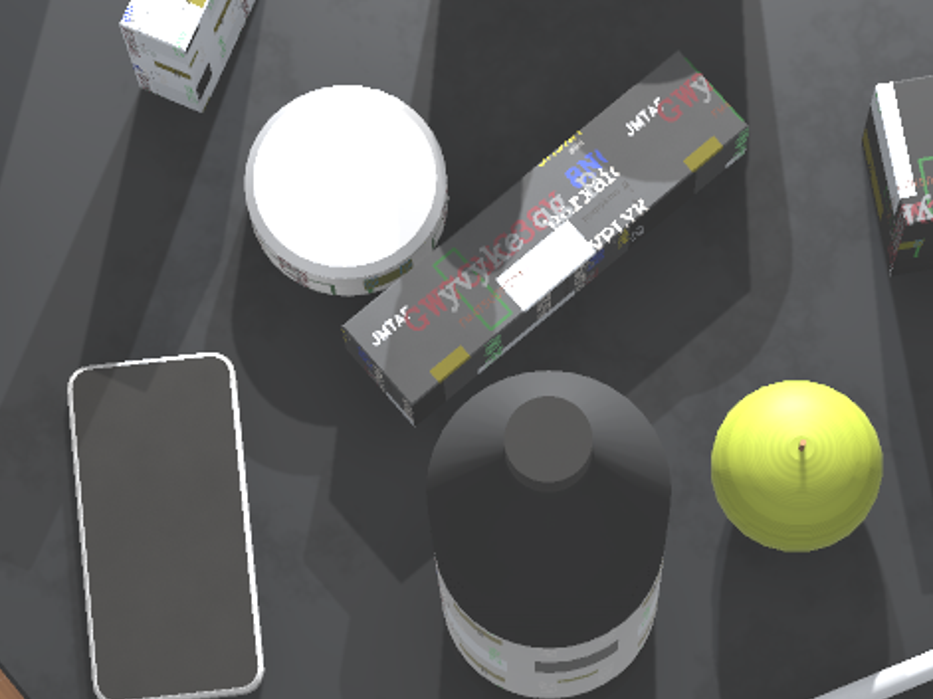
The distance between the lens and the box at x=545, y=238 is 1.58 metres.
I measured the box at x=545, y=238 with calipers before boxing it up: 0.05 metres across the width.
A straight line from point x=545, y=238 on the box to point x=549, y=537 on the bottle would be 0.28 metres long.
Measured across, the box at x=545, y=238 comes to 0.05 metres.
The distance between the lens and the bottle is 1.27 metres.
